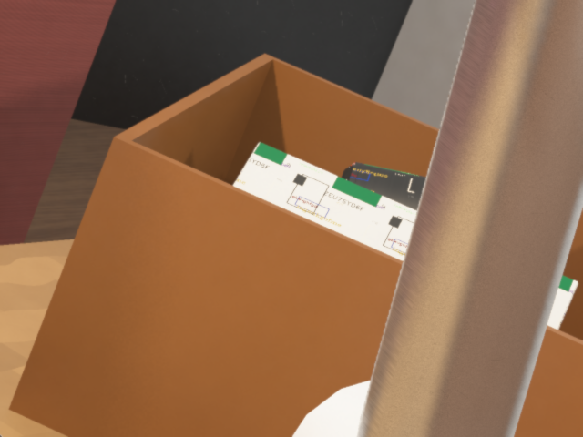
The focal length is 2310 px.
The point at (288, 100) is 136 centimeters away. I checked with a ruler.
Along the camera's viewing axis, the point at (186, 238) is 105 centimeters out.
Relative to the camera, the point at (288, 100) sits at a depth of 136 centimeters.
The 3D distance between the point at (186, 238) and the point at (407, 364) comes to 24 centimeters.
